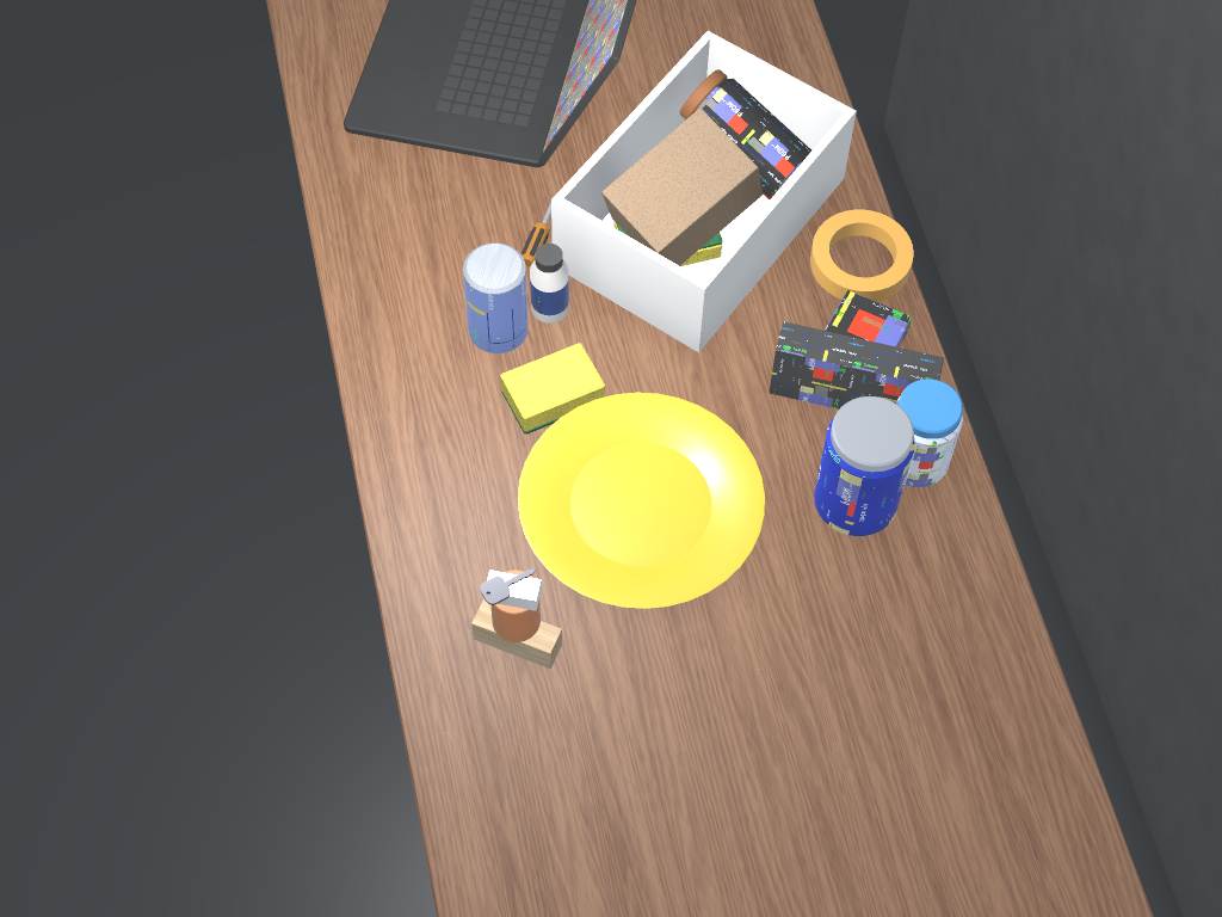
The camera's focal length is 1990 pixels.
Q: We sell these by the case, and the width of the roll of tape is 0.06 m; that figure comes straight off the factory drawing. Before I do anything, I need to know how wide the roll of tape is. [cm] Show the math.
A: True size ≈ 6.0 cm (as stated)
No estimate is needed, so the answer is 6.0 cm.
